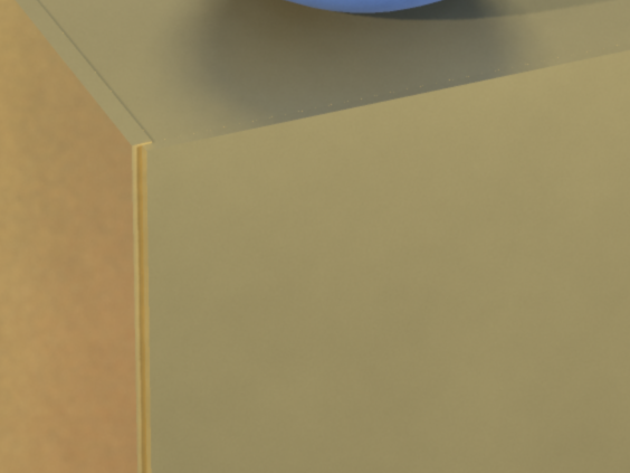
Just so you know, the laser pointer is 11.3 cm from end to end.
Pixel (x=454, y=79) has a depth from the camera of 71.4 cm.
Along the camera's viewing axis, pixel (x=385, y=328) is 74.6 cm out.
